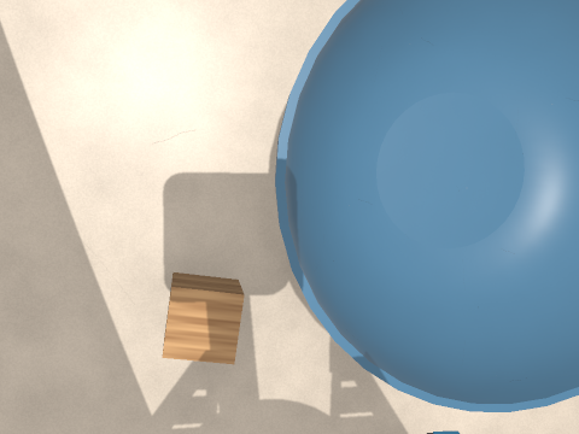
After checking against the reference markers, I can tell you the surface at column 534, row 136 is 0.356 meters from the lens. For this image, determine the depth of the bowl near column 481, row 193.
0.356 meters
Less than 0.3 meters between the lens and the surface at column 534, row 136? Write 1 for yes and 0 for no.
0
